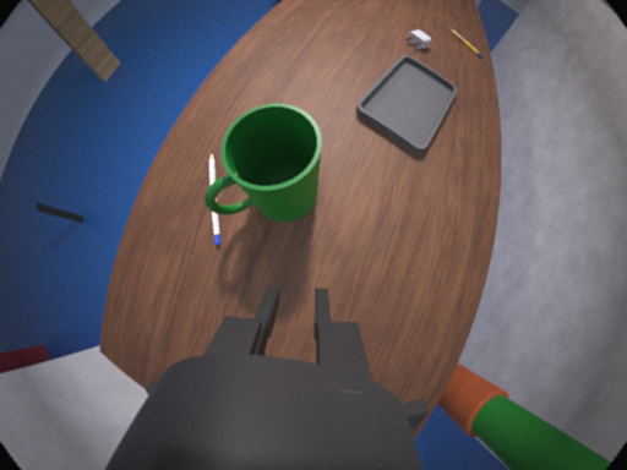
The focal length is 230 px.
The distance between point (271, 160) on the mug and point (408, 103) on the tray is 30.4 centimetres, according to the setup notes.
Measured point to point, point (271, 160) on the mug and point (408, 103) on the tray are 30.4 centimetres apart.
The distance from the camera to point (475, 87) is 41.8 centimetres.
